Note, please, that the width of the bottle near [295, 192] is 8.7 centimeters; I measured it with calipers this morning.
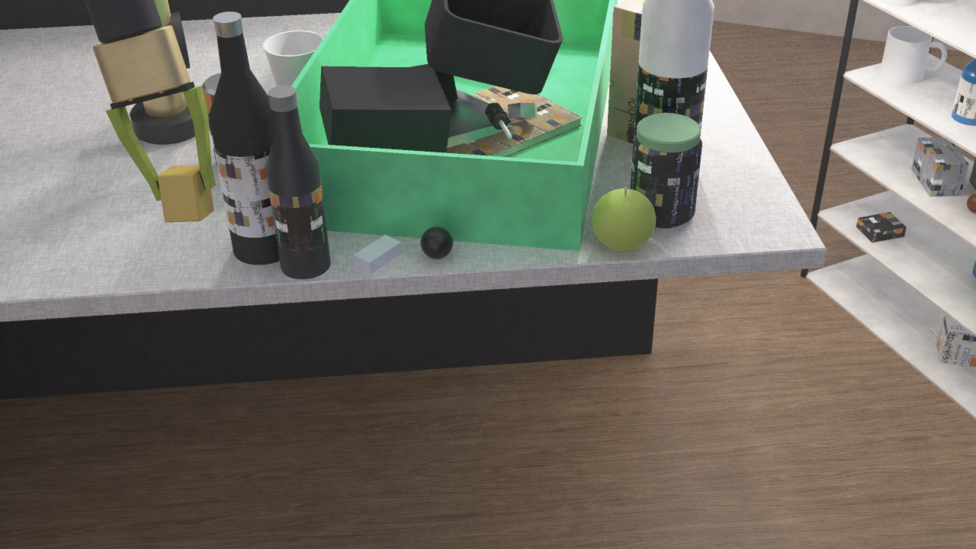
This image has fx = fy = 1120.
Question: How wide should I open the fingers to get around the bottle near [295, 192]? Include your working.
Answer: Real size = 8.7 cm (your figure)
No estimate is needed, so the answer is 8.7 cm.
